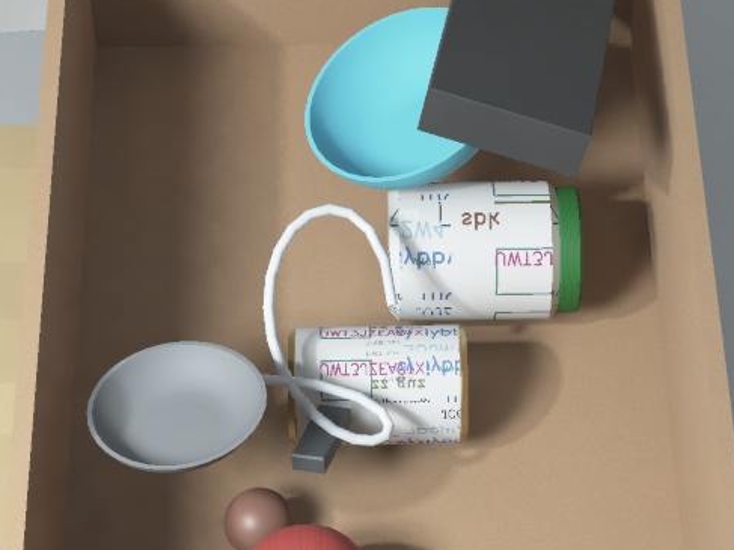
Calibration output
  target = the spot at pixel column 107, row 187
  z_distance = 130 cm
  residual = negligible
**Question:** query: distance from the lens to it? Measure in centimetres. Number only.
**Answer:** 130

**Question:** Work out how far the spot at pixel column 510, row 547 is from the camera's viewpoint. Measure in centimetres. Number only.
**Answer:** 117

